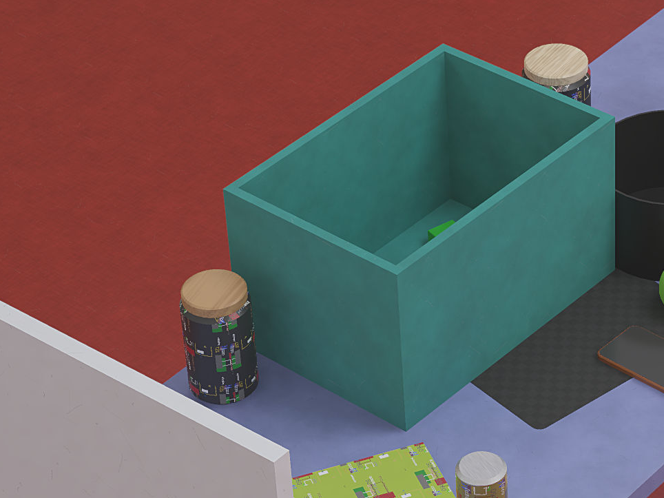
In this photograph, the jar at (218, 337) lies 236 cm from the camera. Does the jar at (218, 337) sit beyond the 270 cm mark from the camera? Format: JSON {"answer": false}
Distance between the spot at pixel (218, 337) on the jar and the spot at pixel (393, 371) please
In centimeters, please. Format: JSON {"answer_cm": 15}
